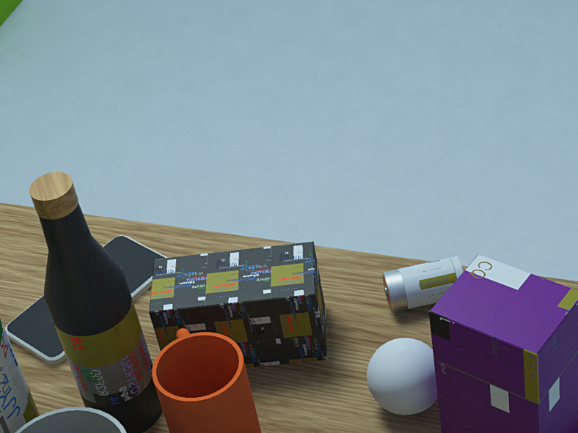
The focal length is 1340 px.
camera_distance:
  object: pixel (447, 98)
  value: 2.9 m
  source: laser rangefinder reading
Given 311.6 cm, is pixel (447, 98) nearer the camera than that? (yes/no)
Yes
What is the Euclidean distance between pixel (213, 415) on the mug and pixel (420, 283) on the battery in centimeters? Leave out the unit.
27
